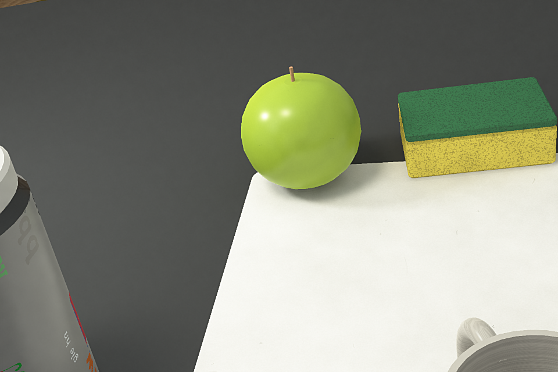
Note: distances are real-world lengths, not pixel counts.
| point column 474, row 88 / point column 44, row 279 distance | 34.9 cm |
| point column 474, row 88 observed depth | 58.8 cm |
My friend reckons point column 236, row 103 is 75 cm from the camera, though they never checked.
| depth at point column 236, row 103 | 71.1 cm |
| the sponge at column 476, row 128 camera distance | 54.1 cm |
